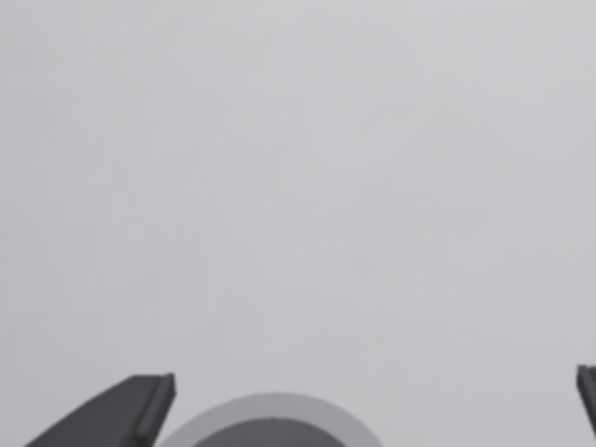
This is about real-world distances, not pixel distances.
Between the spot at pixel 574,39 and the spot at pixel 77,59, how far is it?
about 25.5 centimetres

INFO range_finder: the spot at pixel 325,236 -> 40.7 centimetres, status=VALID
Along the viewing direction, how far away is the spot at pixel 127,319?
about 40.6 centimetres

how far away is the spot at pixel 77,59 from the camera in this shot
about 52.2 centimetres

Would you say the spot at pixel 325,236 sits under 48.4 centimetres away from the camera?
yes

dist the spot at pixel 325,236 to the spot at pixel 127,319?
about 8.6 centimetres

